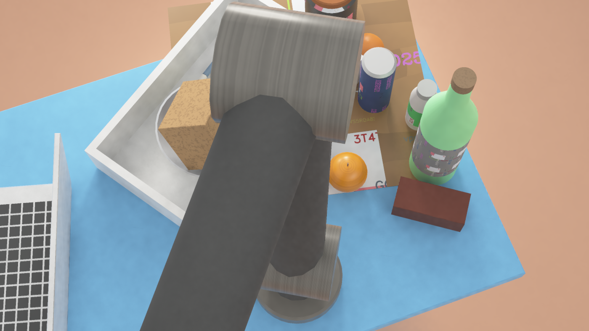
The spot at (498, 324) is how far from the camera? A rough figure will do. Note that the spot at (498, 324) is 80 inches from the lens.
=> 80 inches.
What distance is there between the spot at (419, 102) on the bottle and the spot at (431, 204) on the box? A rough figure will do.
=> 6 inches.
